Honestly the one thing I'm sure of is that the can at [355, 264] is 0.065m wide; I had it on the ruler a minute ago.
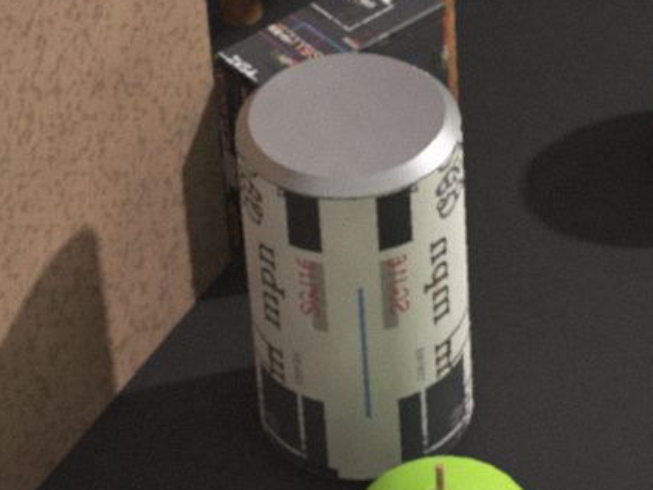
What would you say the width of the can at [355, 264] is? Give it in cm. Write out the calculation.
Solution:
Real size ≈ 6.5 cm (as stated)
So the width is 6.5 cm.
